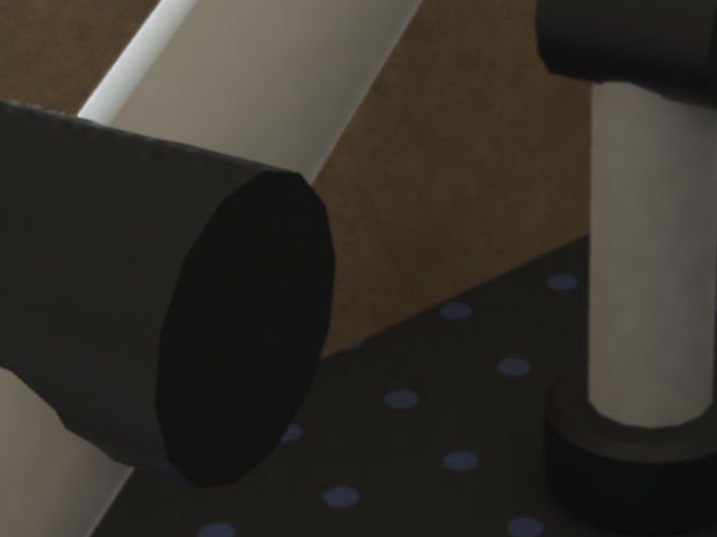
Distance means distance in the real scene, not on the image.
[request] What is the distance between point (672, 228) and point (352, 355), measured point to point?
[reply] I get 0.182 m.
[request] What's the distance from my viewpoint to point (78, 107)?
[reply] Point (78, 107) sits about 0.893 m away.
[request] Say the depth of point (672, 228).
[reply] Somewhere near 0.866 m.
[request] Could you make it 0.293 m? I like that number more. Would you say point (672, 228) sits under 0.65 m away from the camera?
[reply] No.
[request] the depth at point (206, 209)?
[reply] Its depth is about 0.433 m.
